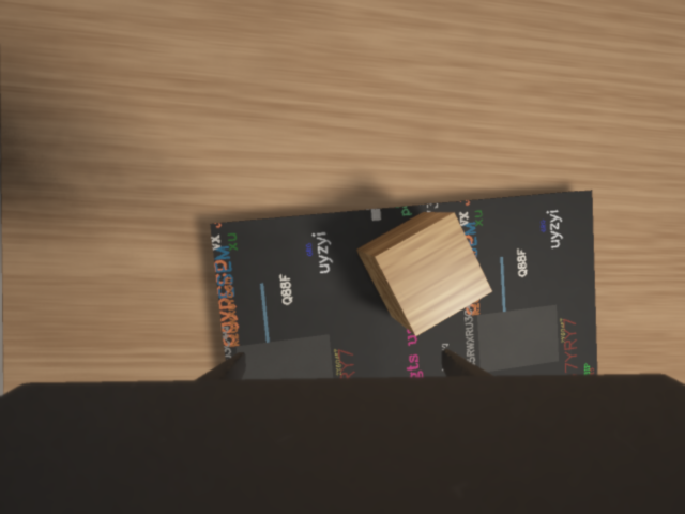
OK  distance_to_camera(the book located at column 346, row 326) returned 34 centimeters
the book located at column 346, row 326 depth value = 34 centimeters
